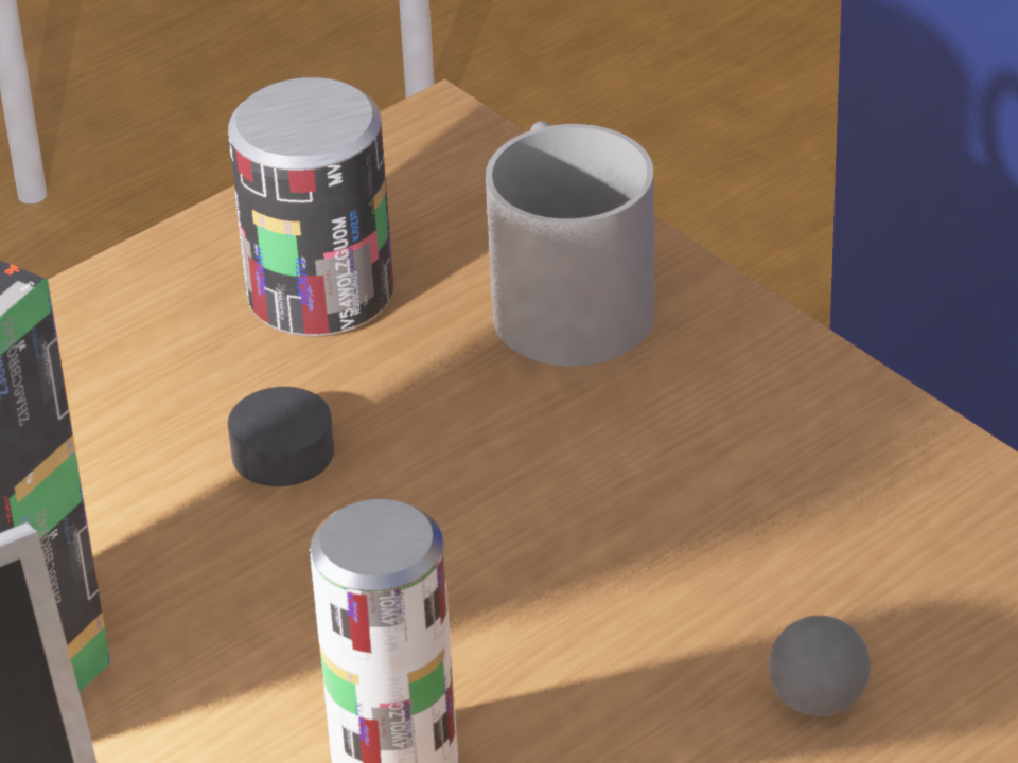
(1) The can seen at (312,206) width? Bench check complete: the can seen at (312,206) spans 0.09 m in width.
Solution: 0.09 m
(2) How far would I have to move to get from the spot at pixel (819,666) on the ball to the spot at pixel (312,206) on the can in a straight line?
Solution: Straight line: 0.44 m.
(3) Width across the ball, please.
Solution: 0.05 m wide.
